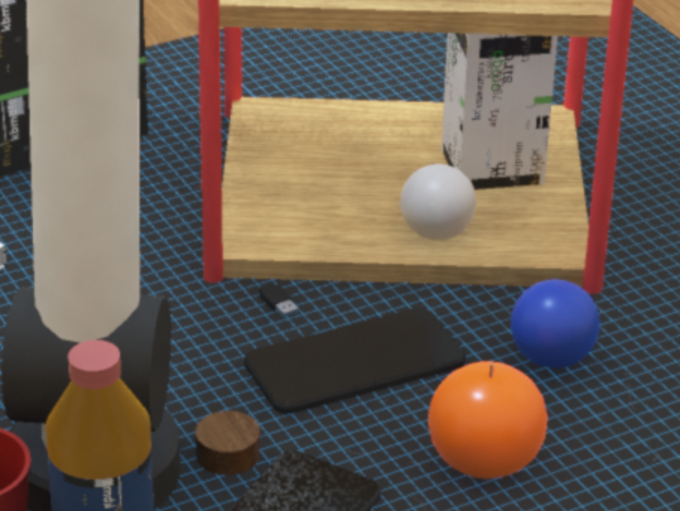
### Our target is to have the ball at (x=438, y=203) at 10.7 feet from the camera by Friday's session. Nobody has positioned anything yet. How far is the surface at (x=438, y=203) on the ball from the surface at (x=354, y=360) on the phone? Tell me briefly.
0.5 feet

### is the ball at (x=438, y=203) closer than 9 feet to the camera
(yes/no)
Yes.

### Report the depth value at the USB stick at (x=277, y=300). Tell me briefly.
It's roughly 5.2 feet from the lens.

